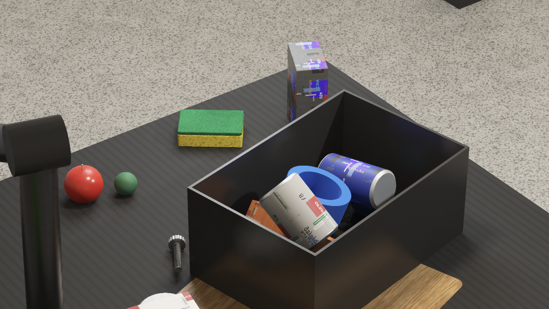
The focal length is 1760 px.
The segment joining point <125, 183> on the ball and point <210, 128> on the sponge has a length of 0.7 feet.
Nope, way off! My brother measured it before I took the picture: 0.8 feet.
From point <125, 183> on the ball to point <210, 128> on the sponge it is 0.8 feet.
